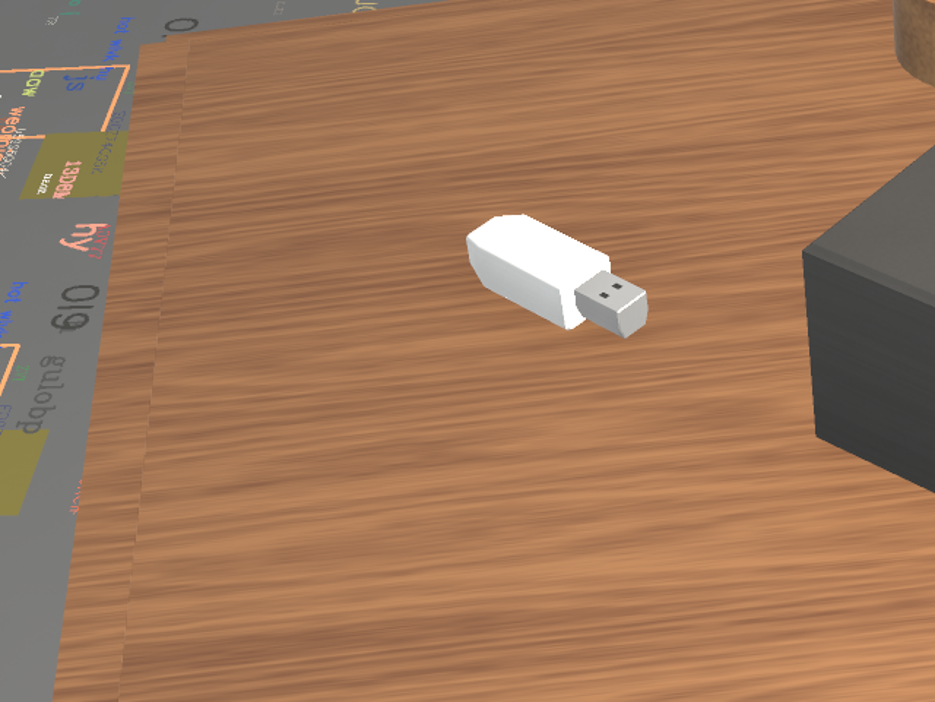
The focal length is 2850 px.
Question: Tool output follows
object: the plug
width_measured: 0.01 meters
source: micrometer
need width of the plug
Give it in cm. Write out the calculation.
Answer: True size ≈ 1.0 cm (given)
So the width is 1.0 cm.
